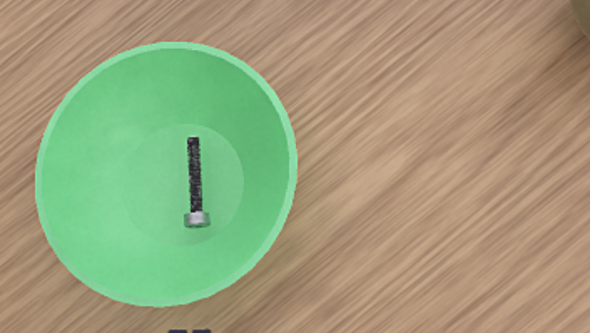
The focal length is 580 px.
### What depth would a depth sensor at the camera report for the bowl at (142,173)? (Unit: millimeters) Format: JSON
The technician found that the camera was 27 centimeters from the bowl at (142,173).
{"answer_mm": 270}

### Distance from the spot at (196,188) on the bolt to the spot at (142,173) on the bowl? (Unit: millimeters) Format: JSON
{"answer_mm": 31}

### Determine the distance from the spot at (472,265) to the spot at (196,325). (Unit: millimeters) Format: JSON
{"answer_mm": 122}

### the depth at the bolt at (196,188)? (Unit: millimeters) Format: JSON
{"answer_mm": 258}

